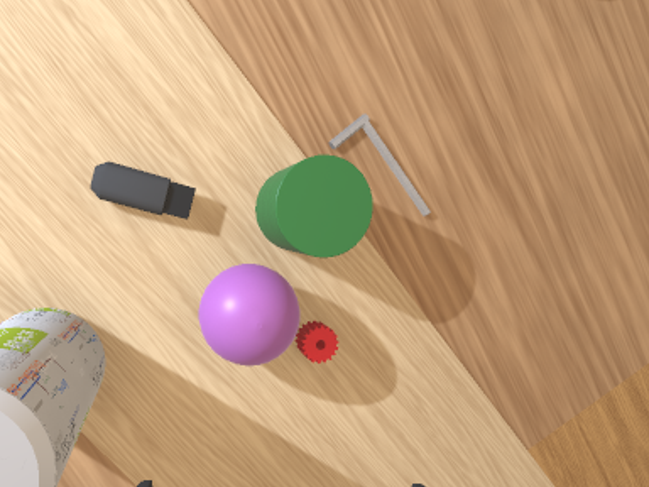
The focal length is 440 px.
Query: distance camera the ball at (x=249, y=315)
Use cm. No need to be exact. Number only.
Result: 21
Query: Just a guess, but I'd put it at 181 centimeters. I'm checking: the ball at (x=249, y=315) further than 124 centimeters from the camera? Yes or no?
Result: No.
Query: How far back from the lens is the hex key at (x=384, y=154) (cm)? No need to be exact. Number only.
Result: 29
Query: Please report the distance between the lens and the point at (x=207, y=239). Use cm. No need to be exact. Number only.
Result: 26
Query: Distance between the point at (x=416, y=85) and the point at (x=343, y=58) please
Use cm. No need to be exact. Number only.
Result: 5
